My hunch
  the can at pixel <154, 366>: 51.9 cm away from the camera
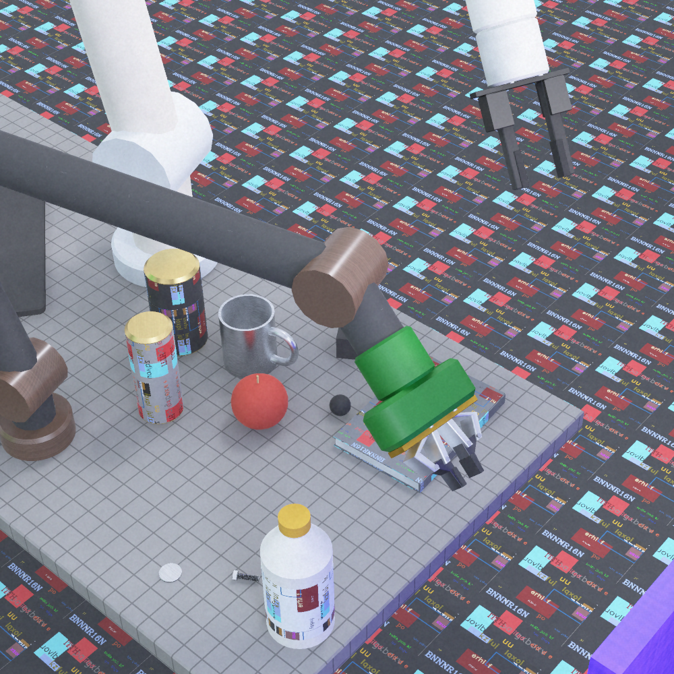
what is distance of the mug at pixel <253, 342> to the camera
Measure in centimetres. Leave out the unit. 150
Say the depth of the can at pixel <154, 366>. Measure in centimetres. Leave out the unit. 141.9
